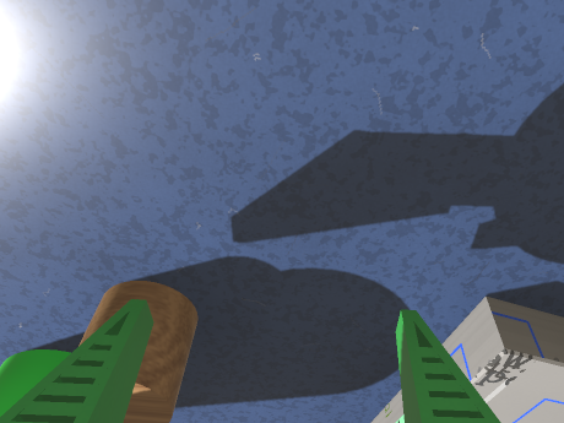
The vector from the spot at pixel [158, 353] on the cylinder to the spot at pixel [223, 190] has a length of 5 cm.
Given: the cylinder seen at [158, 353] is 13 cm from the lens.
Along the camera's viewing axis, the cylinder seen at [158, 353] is 13 cm out.
